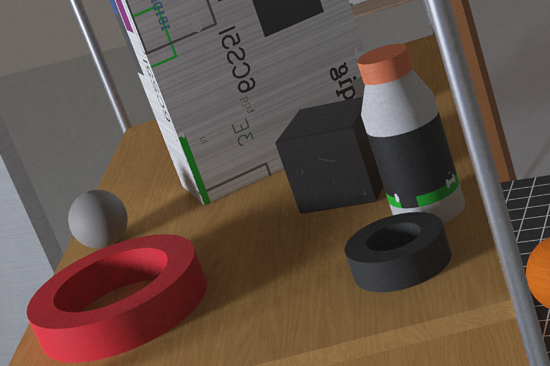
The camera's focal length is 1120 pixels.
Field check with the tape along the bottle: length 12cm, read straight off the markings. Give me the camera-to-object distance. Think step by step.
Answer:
Real size: about 12.0 cm (as stated)
Opposite edges: (380, 47), (429, 212)
Apparent size = sqrt((429 - 380)^2 + (212 - 47)^2) = 172 px
Depth = focal length * real size / apparent size = 1120 * 12.0 / 172 = 78.1 cm
